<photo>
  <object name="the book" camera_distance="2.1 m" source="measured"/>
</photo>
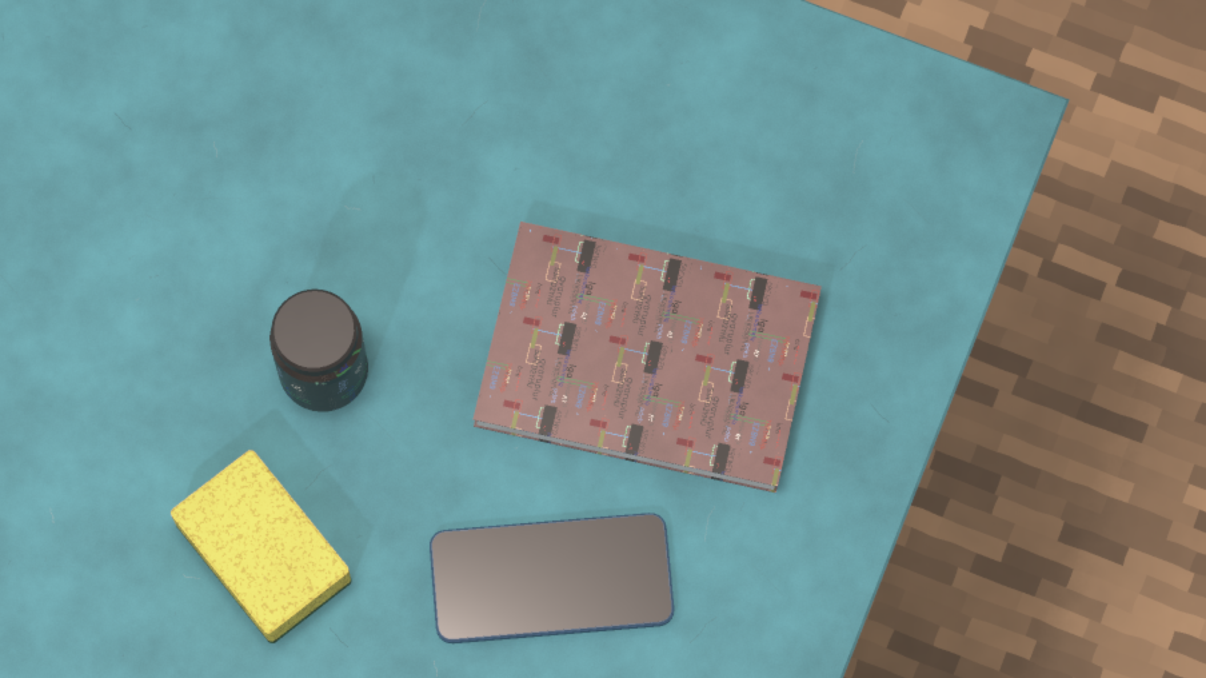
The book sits 2.1 m from the camera.
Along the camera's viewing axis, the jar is 2.03 m out.
